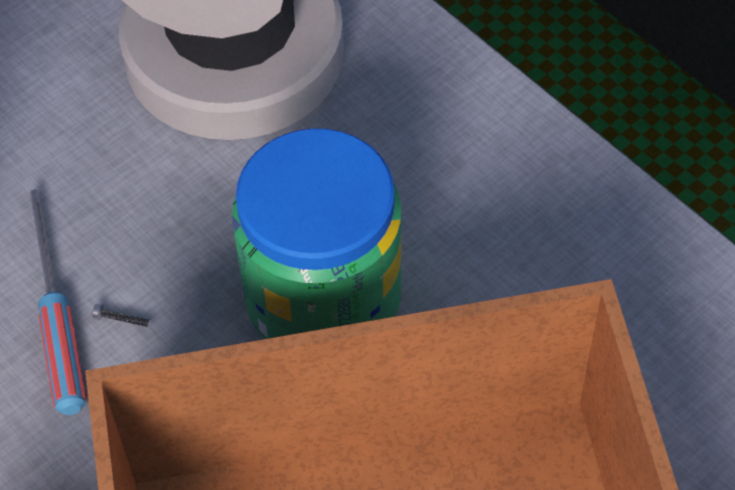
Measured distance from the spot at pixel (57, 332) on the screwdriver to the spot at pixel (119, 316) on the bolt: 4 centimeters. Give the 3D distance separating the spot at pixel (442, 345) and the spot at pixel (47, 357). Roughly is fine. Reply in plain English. Straight line: 26 centimeters.
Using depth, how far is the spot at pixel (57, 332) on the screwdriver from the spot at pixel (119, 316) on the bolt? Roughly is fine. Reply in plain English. I get 4 centimeters.
